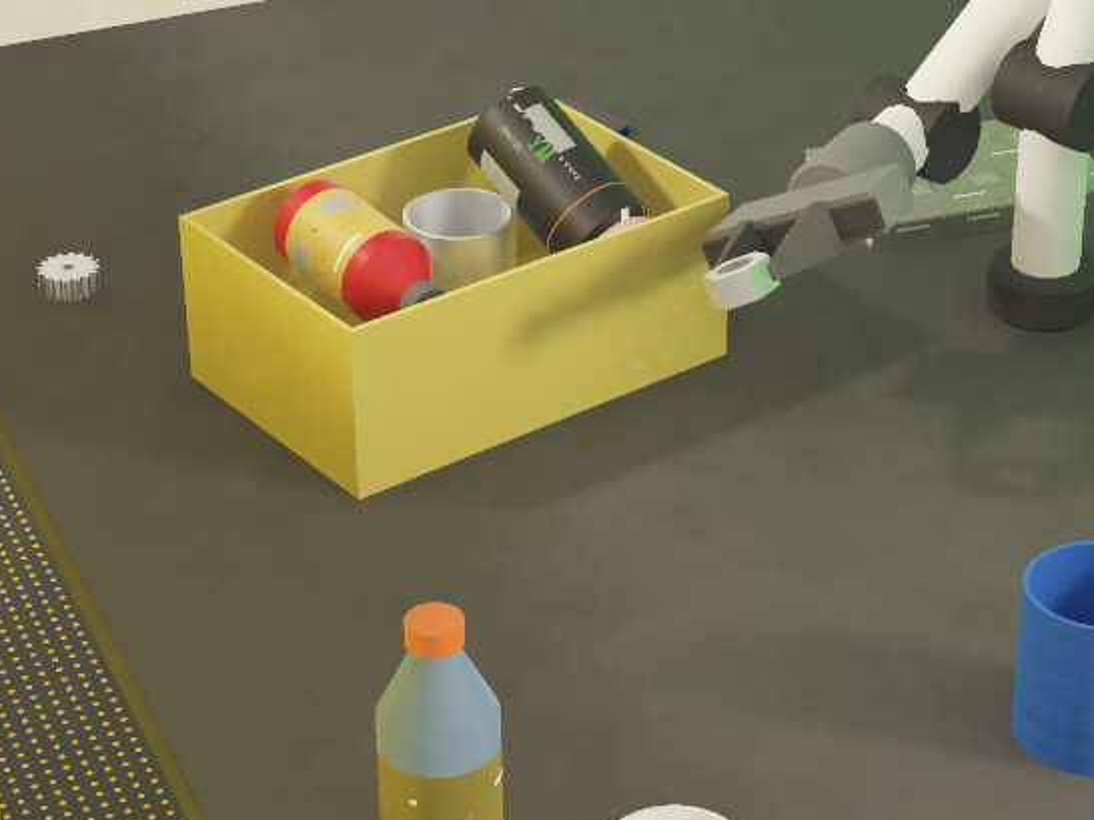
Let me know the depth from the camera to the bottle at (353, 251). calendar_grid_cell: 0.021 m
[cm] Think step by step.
Real size ≈ 6.1 cm
Edges: (330, 293), (388, 218)
Size in the image = √((388 − 330)² + (293 − 218)²) = 95 px
Focal length ≈ 3230 px
Depth = focal length × real size ÷ size in the image = 3230 × 6.1 ÷ 95 = 207.4 cm
